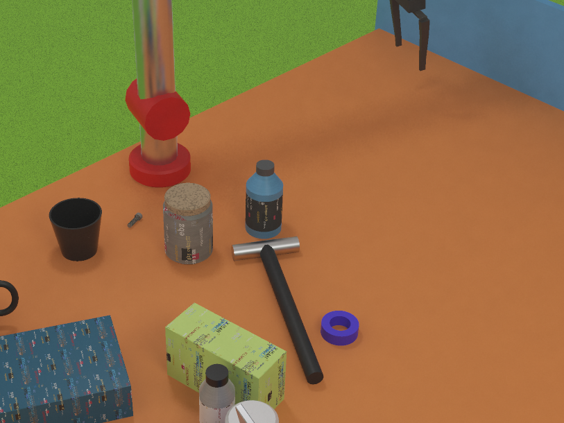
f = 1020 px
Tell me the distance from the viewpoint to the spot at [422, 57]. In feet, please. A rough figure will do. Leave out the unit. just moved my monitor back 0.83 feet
6
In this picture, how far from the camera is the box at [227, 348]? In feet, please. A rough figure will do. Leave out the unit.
5
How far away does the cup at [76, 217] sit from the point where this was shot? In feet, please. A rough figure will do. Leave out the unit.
6
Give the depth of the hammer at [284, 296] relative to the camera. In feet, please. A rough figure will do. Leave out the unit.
5
